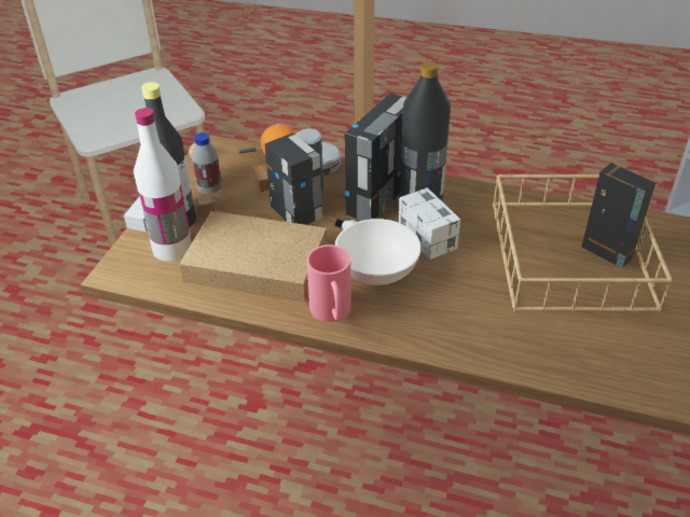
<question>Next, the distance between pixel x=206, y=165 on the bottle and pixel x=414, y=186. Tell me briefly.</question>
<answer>approx 1.4 ft</answer>
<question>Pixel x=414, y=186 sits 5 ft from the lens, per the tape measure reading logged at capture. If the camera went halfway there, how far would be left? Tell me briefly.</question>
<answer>It works out to 2.5 ft.</answer>
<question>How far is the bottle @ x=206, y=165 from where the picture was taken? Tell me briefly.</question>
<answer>The depth is 5.2 ft.</answer>
